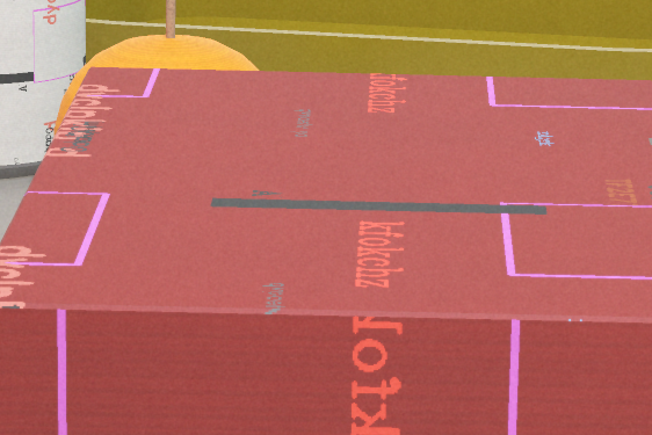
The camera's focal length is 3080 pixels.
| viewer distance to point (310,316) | 54 centimetres |
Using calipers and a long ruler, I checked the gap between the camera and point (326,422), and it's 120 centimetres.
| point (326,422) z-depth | 120 centimetres |
